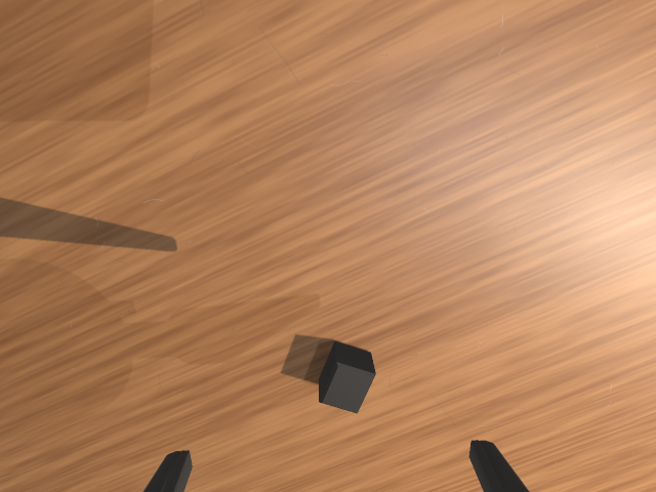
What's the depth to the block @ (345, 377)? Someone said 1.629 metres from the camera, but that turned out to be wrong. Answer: 0.203 metres.
